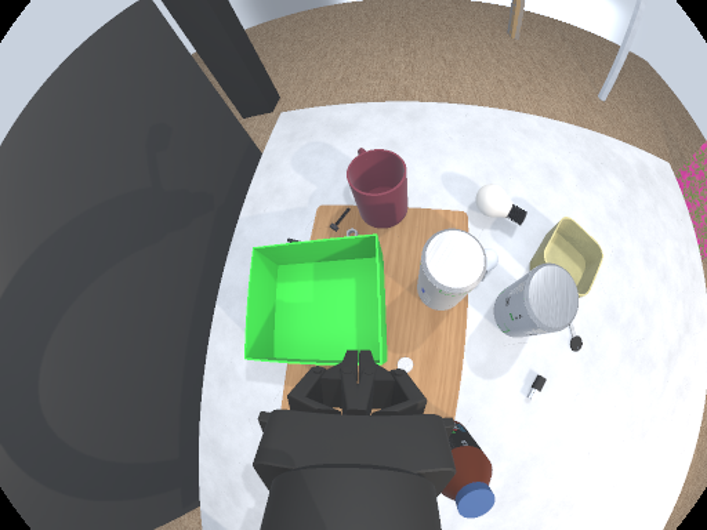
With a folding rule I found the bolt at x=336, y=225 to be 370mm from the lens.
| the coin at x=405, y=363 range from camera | 302mm |
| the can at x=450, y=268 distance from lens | 216mm |
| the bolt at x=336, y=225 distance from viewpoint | 370mm |
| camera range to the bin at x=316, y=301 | 350mm |
